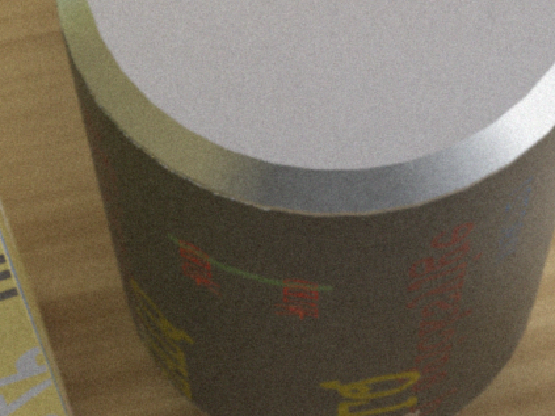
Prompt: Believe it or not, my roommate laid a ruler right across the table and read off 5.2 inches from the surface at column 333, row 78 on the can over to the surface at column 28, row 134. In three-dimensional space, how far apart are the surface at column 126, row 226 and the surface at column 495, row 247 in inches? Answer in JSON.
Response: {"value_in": 2.1}

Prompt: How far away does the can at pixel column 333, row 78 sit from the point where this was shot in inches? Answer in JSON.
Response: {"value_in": 9.9}

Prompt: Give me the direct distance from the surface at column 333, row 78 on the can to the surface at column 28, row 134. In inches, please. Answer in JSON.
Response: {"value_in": 5.2}

